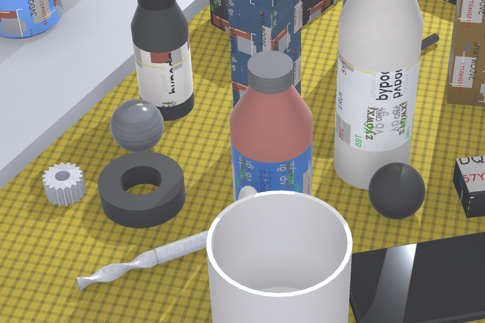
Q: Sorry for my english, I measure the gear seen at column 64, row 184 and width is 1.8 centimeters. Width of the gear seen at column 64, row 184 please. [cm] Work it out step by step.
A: Actual span ≈ 1.8 cm (as stated)
So the width is 1.8 cm.
